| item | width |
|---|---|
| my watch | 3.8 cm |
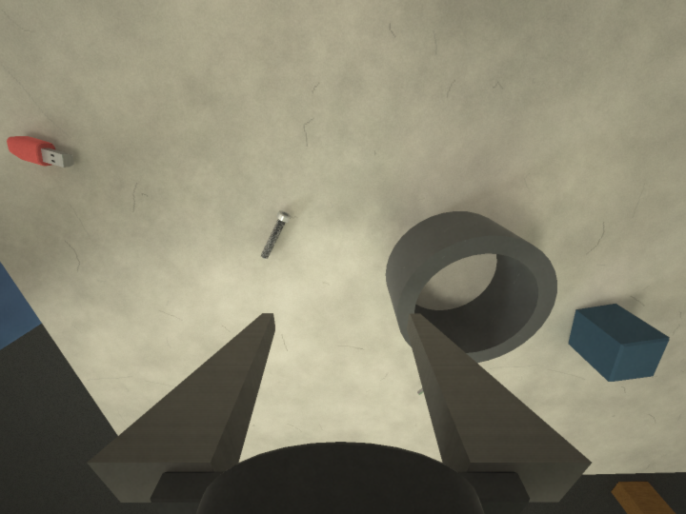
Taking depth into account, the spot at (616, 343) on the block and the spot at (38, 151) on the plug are 40.3 cm apart.
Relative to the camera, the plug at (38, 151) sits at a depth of 15.8 cm.
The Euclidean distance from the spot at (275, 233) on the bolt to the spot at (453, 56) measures 15.1 cm.
